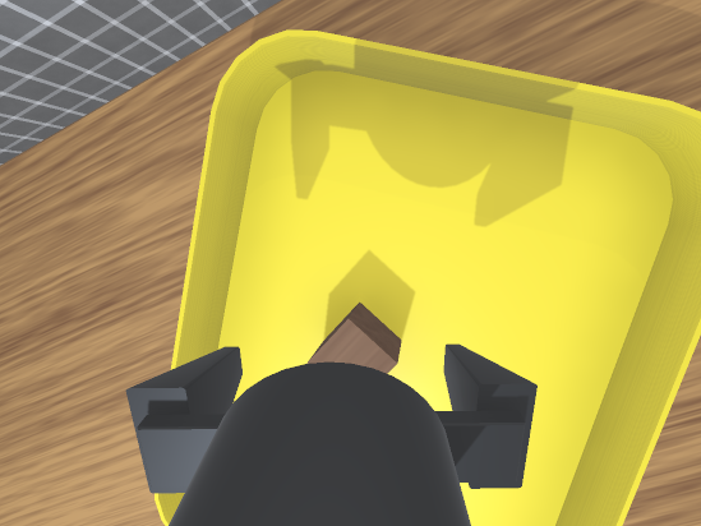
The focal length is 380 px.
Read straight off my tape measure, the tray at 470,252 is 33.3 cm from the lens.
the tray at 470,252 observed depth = 33.3 cm.
